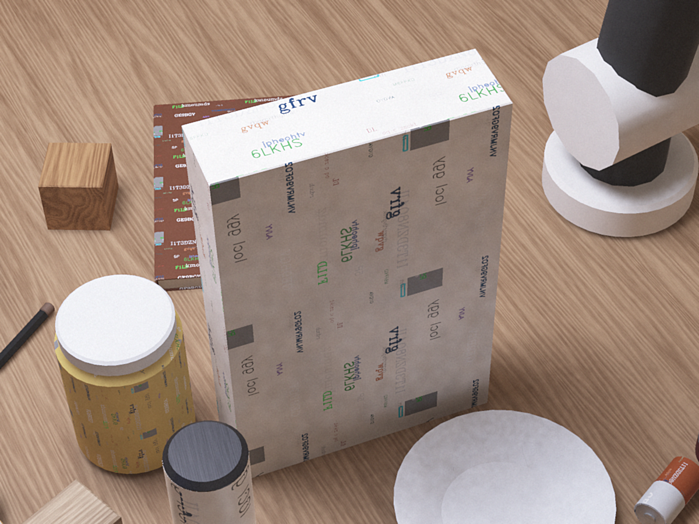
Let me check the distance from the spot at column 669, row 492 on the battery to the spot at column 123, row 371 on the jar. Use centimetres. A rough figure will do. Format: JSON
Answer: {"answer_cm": 38}
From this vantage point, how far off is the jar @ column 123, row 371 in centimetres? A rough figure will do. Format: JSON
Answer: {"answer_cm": 101}
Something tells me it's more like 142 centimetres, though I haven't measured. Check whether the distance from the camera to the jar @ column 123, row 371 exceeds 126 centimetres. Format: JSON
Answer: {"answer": false}
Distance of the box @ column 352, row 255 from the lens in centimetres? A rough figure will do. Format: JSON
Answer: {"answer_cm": 96}
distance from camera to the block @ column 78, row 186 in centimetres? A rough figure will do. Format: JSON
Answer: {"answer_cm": 122}
